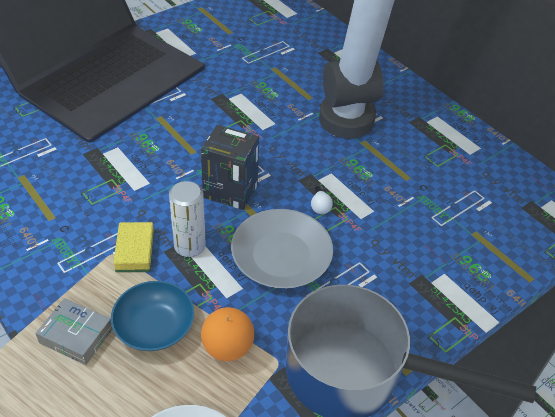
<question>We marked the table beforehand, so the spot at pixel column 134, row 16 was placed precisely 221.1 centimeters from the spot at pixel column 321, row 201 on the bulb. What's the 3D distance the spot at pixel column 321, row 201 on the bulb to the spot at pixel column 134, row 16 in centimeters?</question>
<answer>221.1</answer>
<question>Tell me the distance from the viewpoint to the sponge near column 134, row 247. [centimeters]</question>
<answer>113.7</answer>
